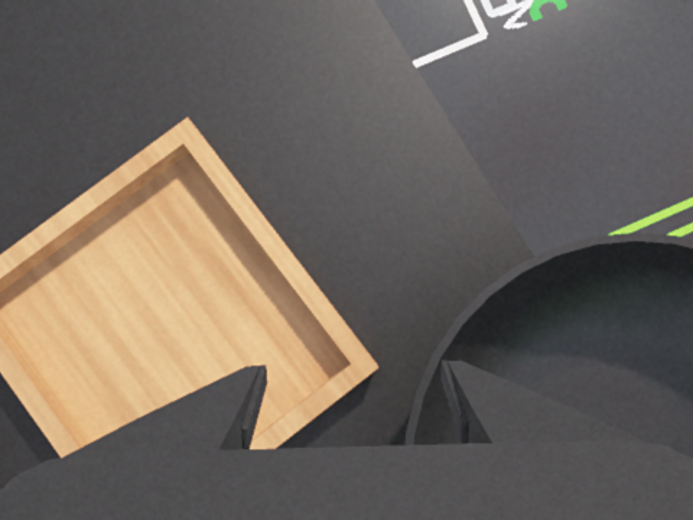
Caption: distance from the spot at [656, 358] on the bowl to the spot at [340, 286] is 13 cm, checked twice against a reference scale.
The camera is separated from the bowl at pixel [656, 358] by 25 cm.
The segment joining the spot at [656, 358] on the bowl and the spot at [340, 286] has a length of 13 cm.
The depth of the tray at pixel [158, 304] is 25 cm.
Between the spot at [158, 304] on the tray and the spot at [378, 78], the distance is 13 cm.
